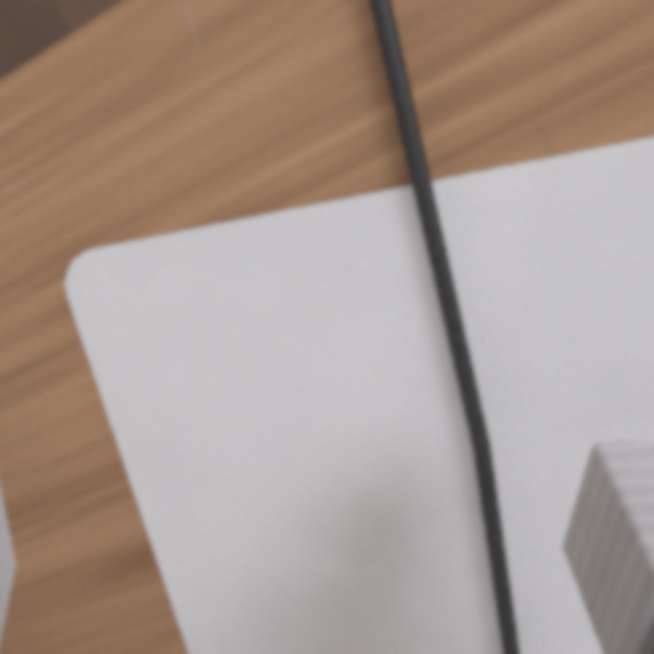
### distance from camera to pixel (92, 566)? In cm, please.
Approx. 20.8 cm.

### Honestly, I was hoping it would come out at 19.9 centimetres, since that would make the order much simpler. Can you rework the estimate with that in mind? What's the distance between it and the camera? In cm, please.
Approx. 20.8 cm.

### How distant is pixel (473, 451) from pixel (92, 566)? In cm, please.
Approx. 8.9 cm.

